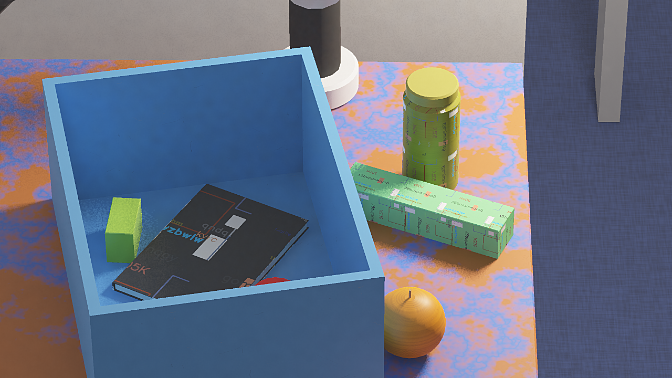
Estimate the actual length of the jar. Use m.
0.13 metres
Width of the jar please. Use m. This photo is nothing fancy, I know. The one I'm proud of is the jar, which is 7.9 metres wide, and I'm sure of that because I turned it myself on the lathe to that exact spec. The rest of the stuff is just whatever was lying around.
Roughly 0.06 metres. The 7.9 metres figure must have the wrong number or unit.
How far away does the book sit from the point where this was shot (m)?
3.25 metres
